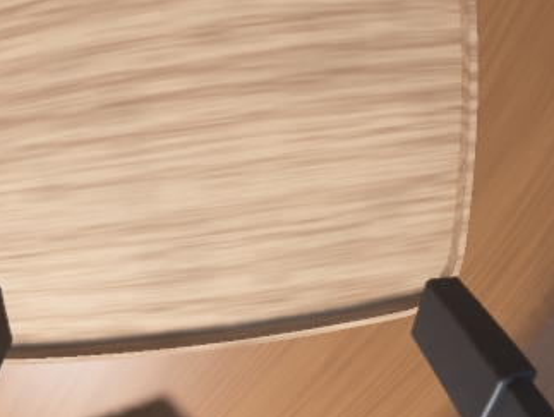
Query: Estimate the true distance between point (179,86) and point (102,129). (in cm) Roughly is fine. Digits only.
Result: 4
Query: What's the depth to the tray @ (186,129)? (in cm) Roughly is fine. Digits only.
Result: 21
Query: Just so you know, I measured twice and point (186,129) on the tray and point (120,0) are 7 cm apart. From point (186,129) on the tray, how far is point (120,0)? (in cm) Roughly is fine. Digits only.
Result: 7
